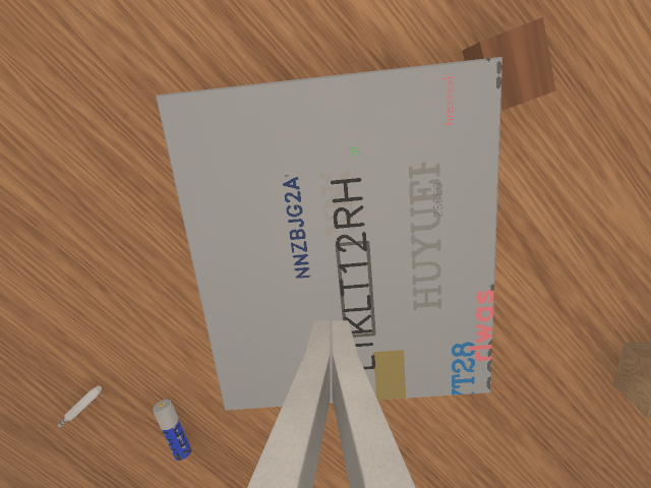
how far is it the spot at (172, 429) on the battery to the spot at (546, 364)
about 294 millimetres

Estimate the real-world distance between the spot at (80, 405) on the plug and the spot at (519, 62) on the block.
about 386 millimetres

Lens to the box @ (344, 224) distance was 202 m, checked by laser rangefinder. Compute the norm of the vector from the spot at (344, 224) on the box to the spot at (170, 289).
about 157 millimetres

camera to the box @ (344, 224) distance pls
Roughly 202 millimetres. The 202 m figure must have the wrong number or unit.

